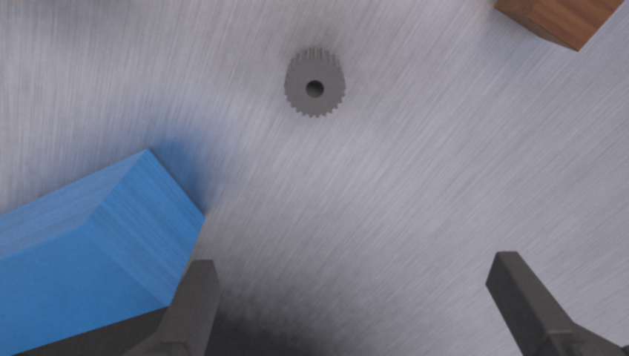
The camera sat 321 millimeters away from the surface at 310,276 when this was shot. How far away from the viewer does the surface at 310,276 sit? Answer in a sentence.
I'll go with the given 321 millimeters.
